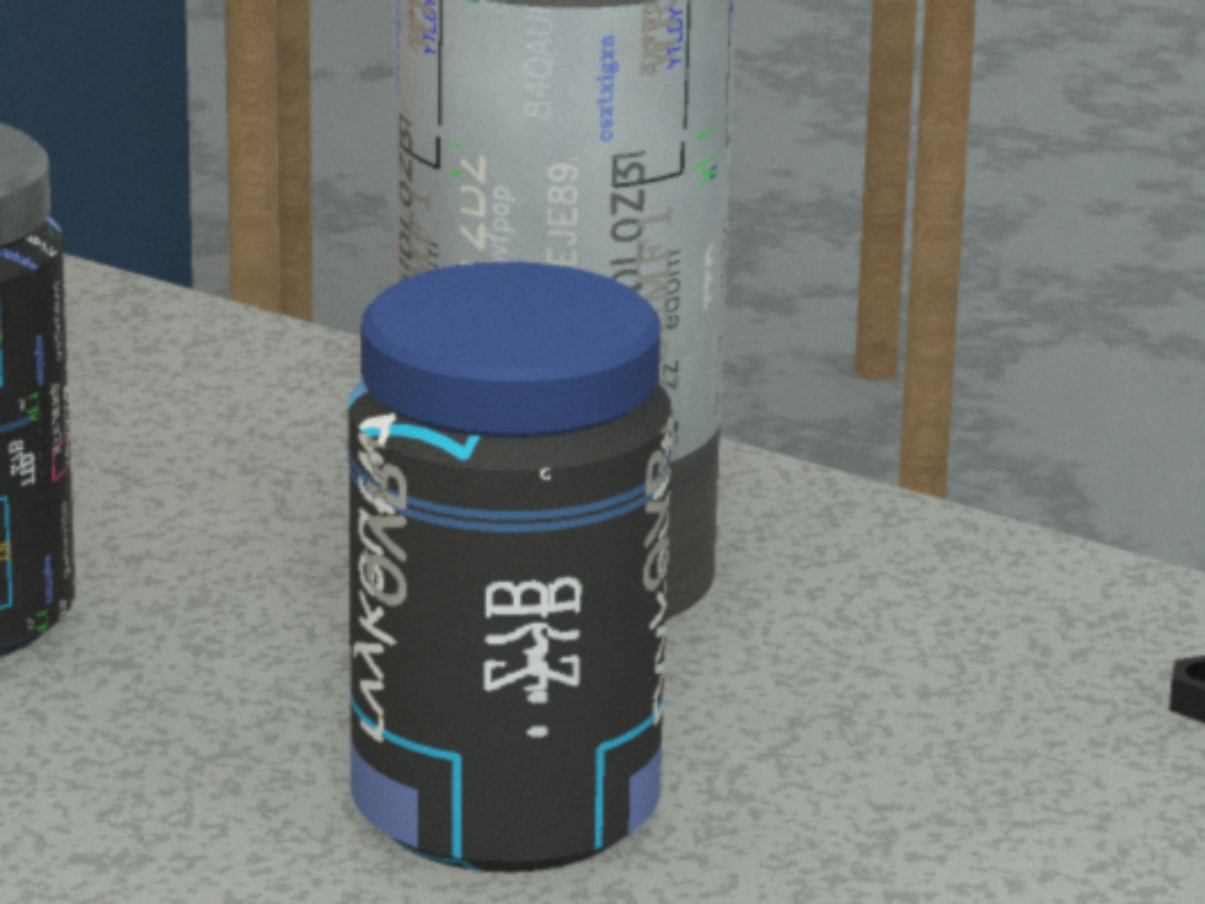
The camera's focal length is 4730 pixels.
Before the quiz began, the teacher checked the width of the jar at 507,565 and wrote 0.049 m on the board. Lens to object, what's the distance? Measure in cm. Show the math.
True size = 4.9 cm (from the question)
Opposite edges: (350, 567), (665, 567)
Size in pixels = 665 - 350 = 315 px
Depth = focal length · true size / size in pixels = 4730 · 4.9 / 315 = 73.6 cm
